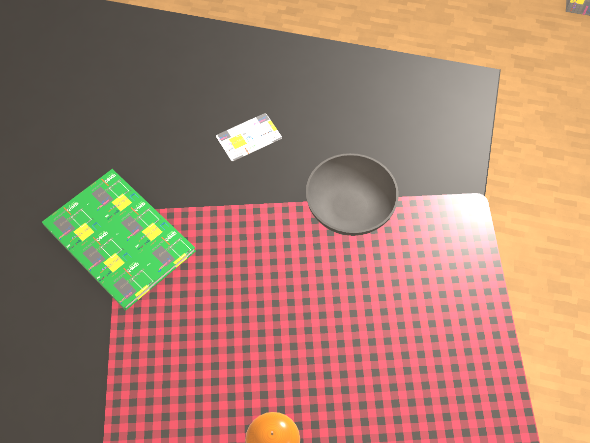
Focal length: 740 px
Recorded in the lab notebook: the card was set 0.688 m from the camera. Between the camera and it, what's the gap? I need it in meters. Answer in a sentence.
The camera is separated from the card by 0.688 m.
